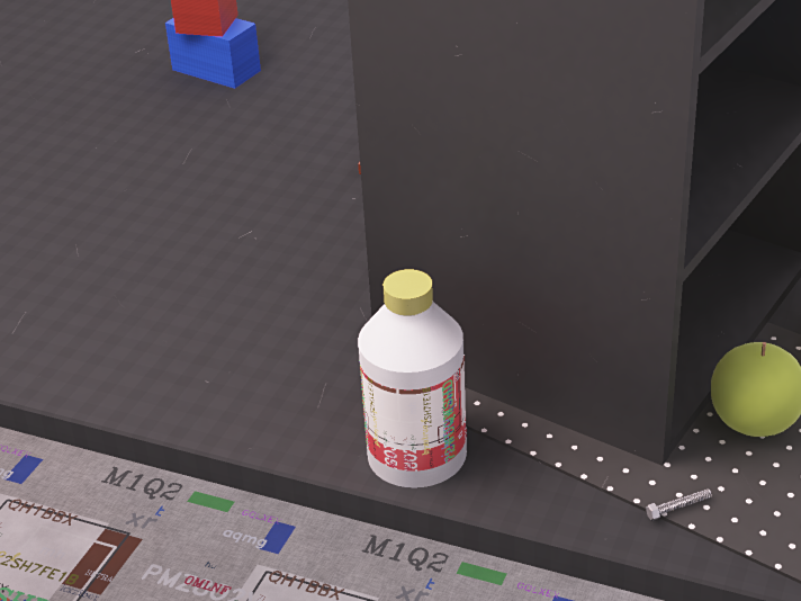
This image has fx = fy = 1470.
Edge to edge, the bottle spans 6.4 cm.
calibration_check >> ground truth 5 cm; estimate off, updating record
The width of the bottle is 5 cm.
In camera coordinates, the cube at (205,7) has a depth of 105.4 cm.
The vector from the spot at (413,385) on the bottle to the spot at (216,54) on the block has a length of 45.5 cm.
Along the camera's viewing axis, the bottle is 70.7 cm out.
